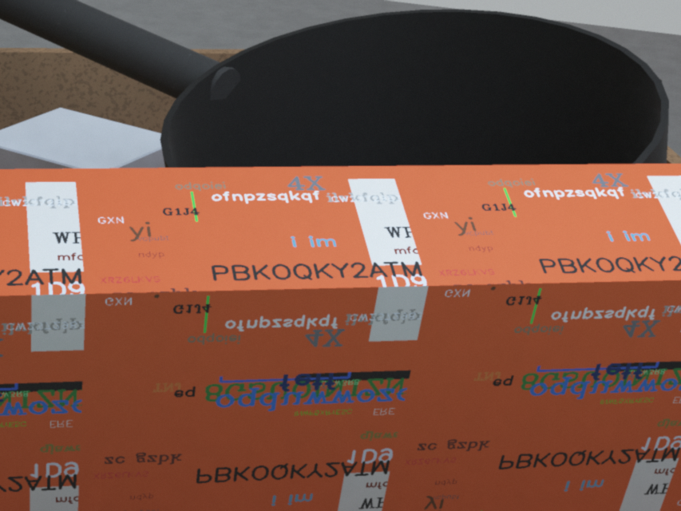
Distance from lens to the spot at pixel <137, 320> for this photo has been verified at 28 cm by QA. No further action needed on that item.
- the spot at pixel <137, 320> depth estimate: 28 cm
